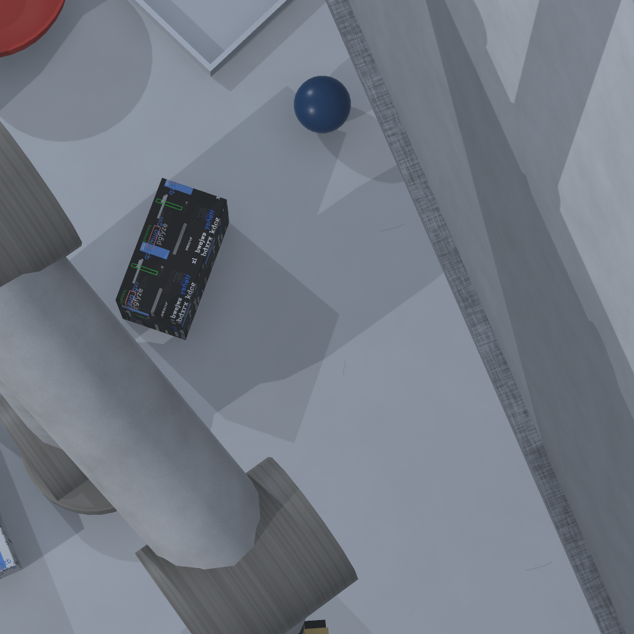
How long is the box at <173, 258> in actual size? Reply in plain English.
My estimate is 0.14m.
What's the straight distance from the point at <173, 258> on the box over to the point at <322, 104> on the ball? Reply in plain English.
Roughly 0.22m.
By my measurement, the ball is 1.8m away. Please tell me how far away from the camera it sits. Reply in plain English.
That's 1.8m.
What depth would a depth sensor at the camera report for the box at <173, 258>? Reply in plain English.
1.74m from the camera.
